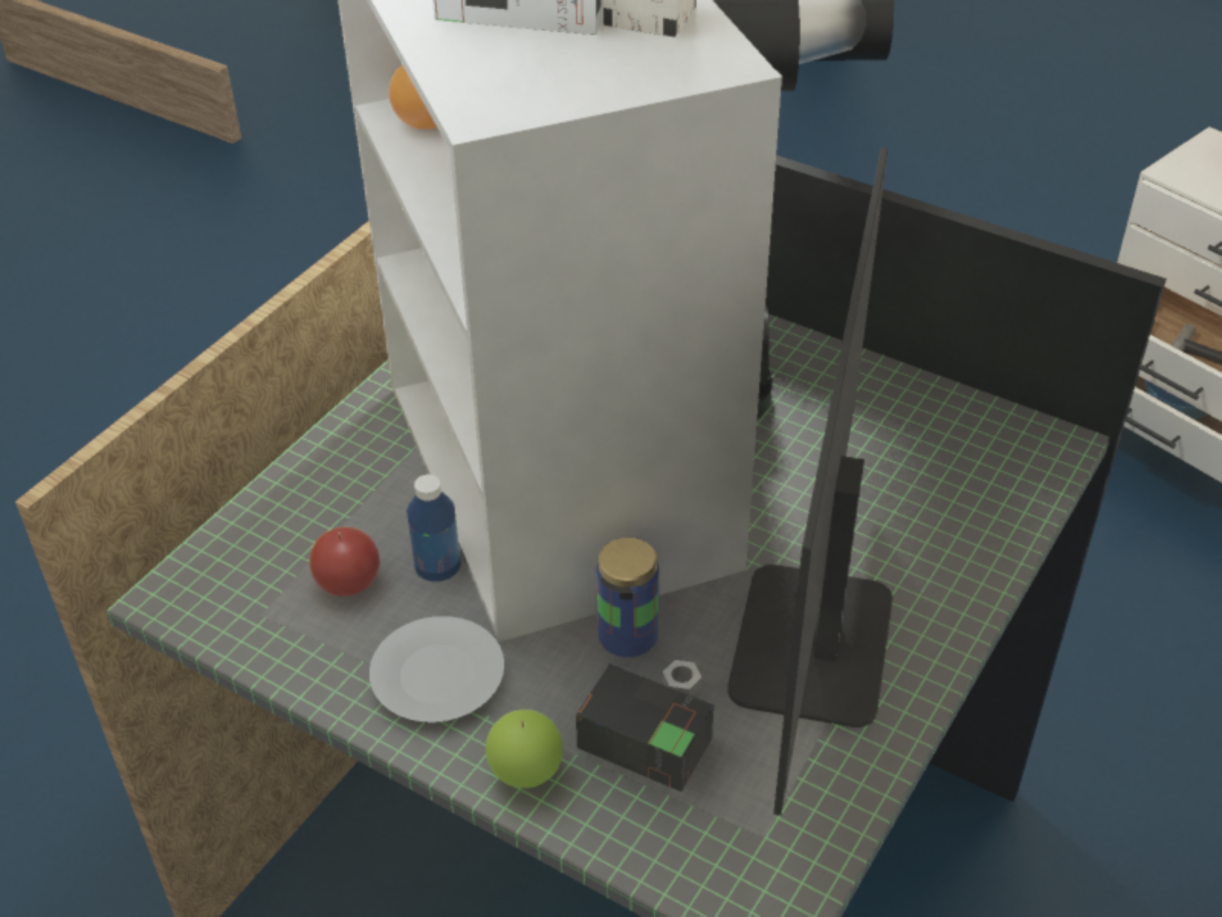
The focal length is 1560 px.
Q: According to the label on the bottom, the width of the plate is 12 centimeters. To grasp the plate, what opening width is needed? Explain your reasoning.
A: Physical size ≈ 12.0 cm (as stated)
So the width is 12.0 cm.
